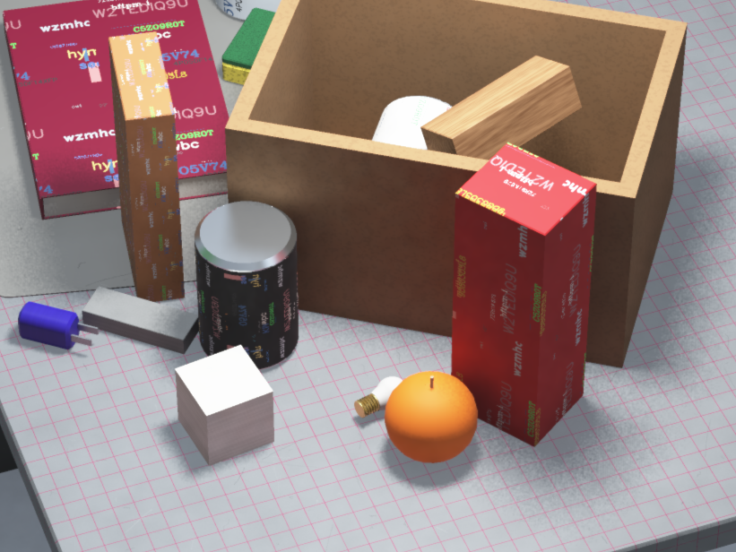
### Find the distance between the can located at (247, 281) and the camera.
2.36 metres.

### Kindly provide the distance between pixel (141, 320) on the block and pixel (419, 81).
0.29 metres.

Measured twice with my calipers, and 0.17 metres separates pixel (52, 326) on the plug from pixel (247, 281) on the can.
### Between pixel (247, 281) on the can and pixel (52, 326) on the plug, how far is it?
0.17 metres.

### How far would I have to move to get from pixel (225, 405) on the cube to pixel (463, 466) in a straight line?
0.18 metres.

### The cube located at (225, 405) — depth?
2.39 metres.

